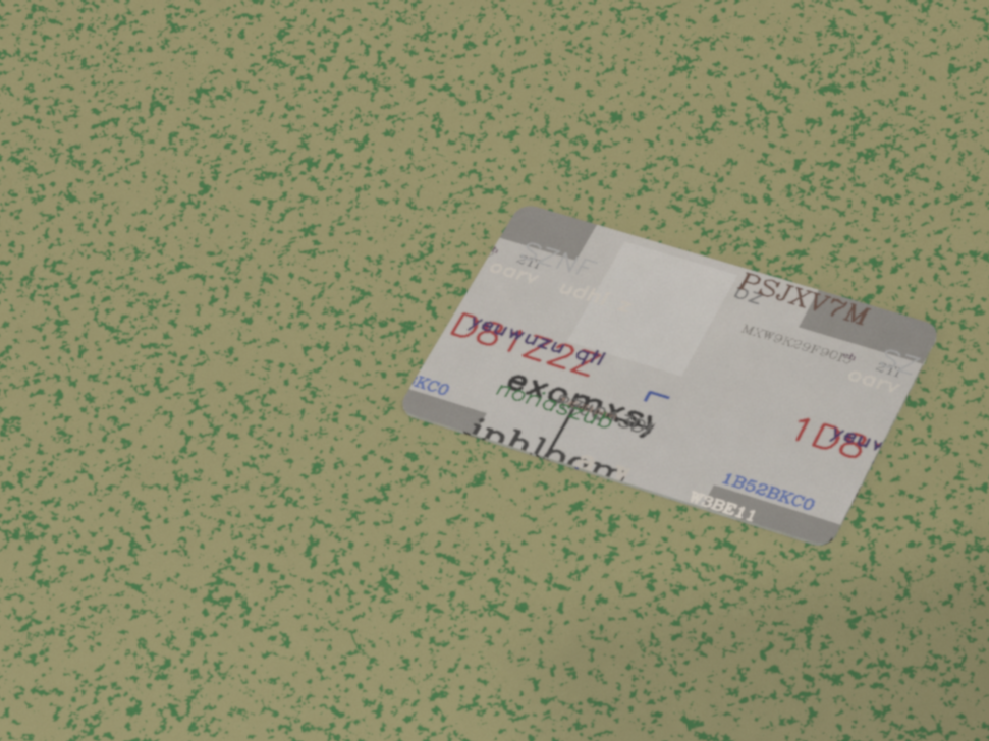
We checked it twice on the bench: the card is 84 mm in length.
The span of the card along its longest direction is 84 mm.
